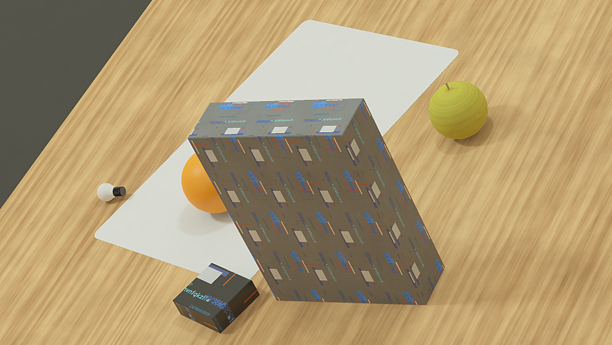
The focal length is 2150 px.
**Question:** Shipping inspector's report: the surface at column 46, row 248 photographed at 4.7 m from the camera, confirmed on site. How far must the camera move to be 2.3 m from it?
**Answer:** 2.4 m

